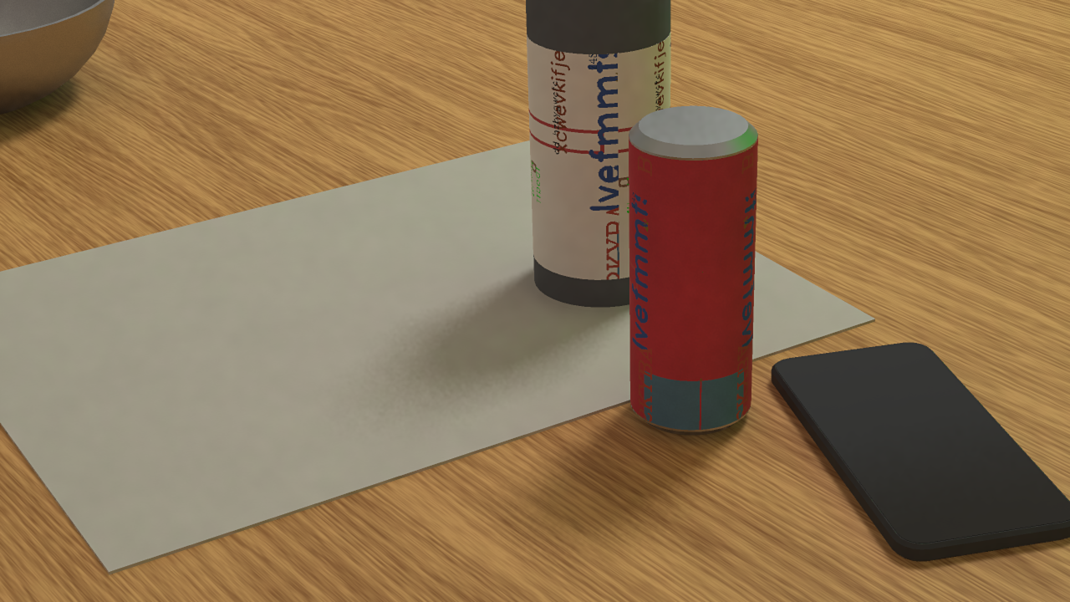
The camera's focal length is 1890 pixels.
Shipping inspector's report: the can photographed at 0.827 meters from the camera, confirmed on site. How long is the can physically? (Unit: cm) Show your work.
Depth ≈ 82.7 cm (given)
Endpoints: (693, 106), (693, 435)
Apparent size = 435 - 106 = 329 px
True size = depth * apparent size / focal length = 82.7 * 329 / 1890 = 14.4 cm
